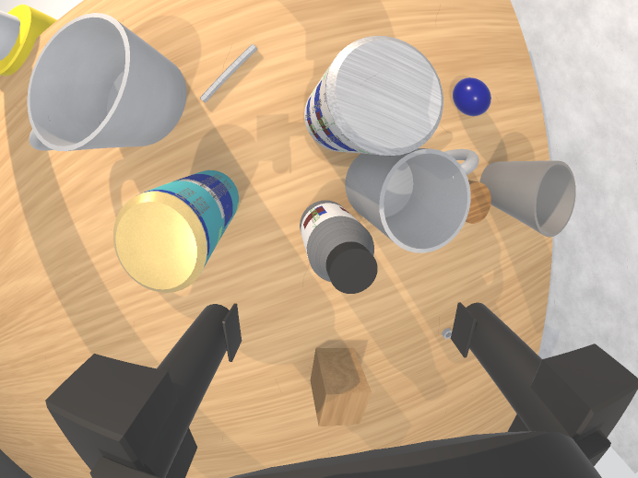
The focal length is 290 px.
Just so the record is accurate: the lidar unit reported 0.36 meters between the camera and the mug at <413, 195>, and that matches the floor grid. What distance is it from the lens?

0.36 meters

